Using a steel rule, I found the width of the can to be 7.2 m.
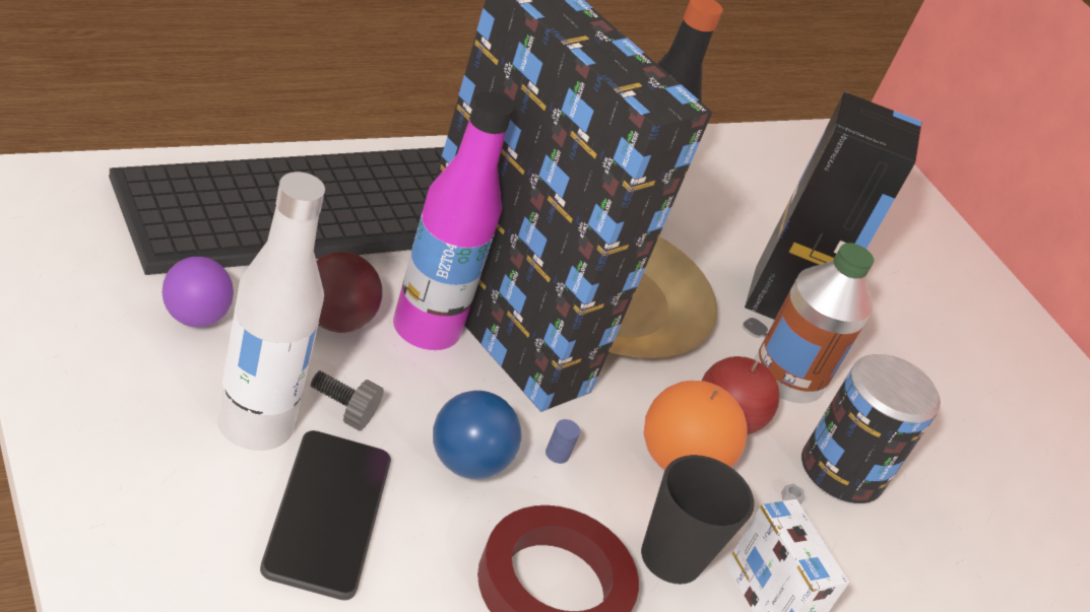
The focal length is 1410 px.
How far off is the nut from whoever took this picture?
115.8 centimetres
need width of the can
I think there's been a mix-up: it looks like 7.2 centimetres, not 7.2 m.
